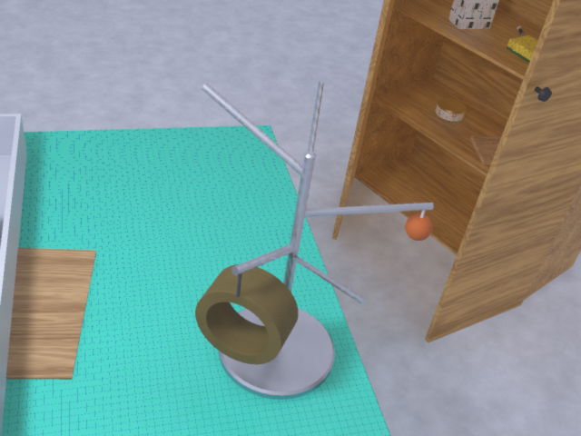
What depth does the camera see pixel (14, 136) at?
102.2 cm

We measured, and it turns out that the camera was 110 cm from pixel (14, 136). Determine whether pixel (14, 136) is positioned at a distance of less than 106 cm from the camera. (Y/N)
N

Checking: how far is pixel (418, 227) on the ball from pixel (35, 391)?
50.4 cm

